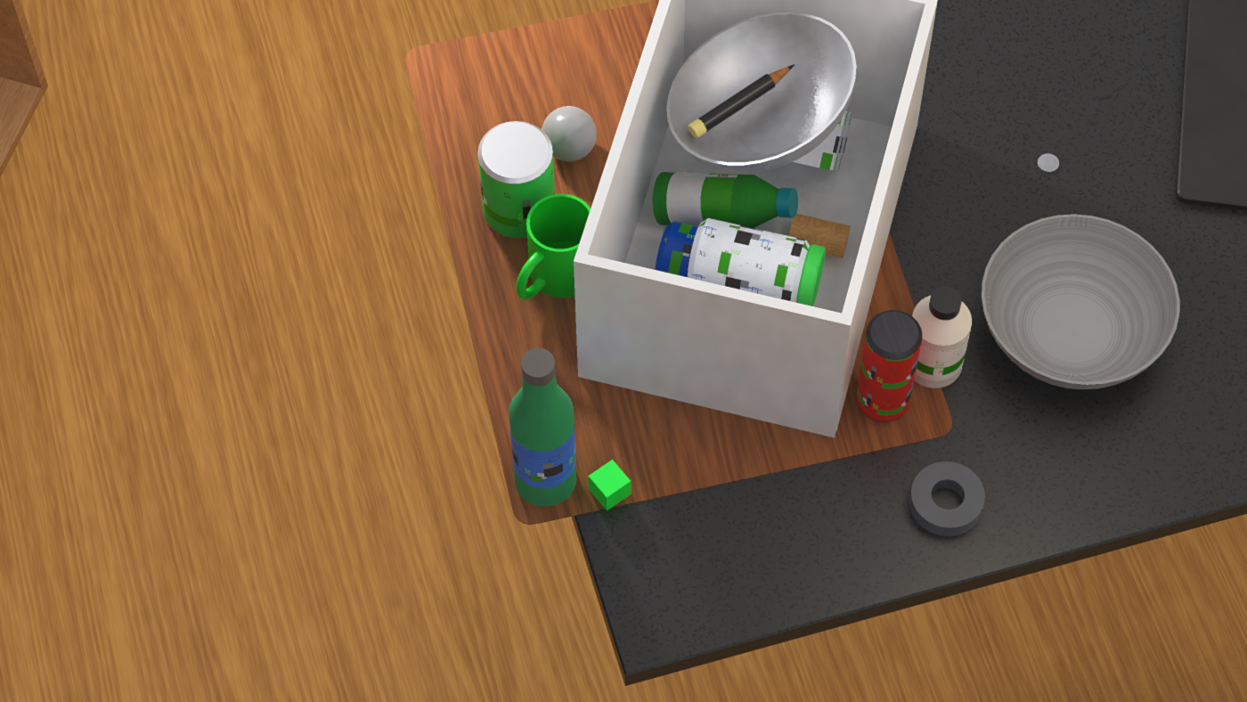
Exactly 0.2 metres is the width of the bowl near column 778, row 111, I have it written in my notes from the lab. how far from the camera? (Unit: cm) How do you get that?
Physical size: about 20.0 cm (from the question)
Endpoints: (671, 132), (853, 54)
Size in pixels = sqrt((853 - 671)^2 + (132 - 54)^2) = 198 px
Focal length: about 2680 px
Distance from the camera = focal length * physical size / size in pixels = 2680 * 20.0 / 198 = 270.7 cm
